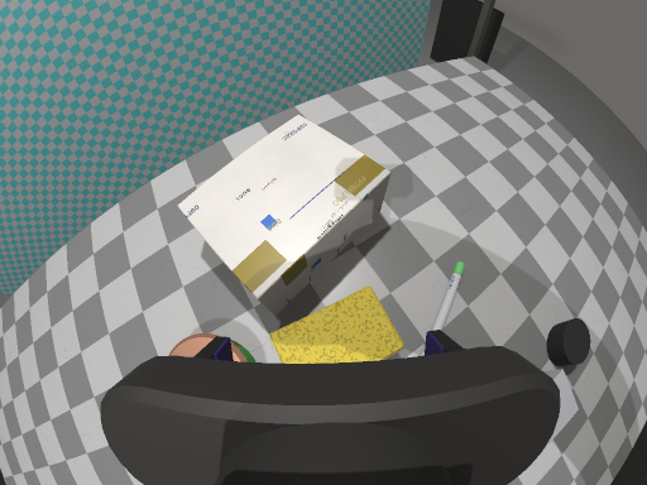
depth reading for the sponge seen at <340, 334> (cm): 20.8
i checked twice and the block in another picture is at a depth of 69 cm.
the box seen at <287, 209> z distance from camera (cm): 21.6
